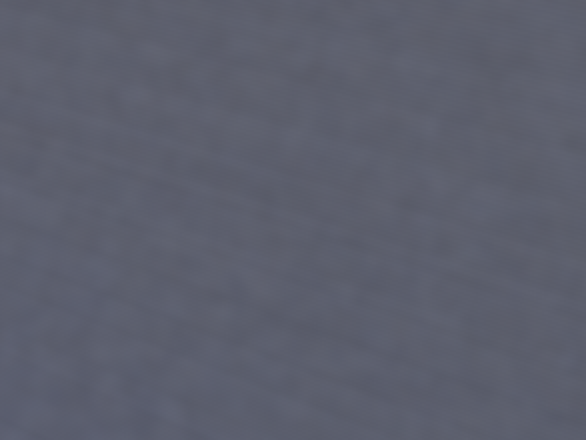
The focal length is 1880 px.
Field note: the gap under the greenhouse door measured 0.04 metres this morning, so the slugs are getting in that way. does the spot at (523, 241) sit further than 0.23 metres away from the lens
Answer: No.
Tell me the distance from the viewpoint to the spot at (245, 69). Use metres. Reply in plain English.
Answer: Roughly 0.21 metres.
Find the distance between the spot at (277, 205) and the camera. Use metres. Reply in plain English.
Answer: Somewhere near 0.22 metres.
